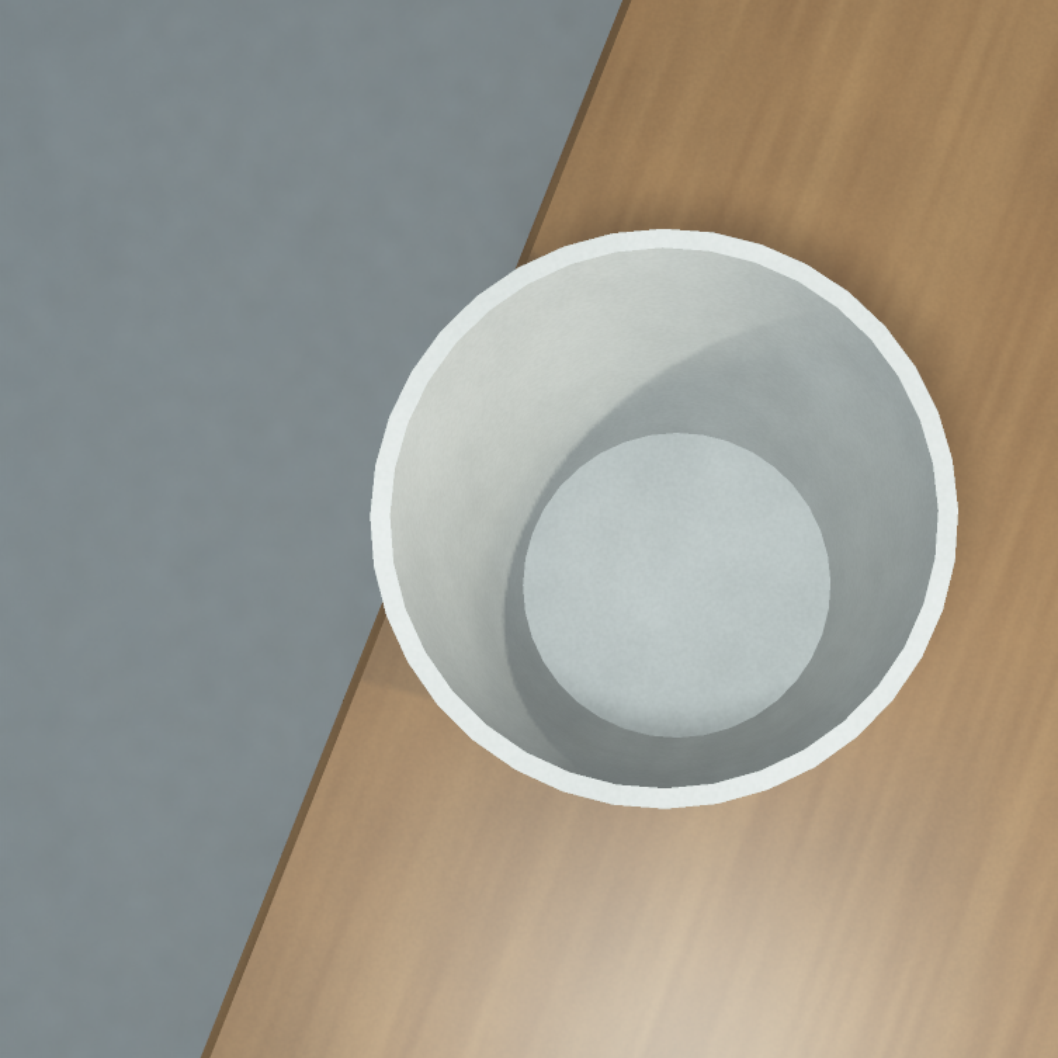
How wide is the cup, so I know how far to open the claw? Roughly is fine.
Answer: Close to 9 cm.
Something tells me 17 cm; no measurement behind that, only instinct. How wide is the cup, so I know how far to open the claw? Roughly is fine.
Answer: Around 9 cm across.
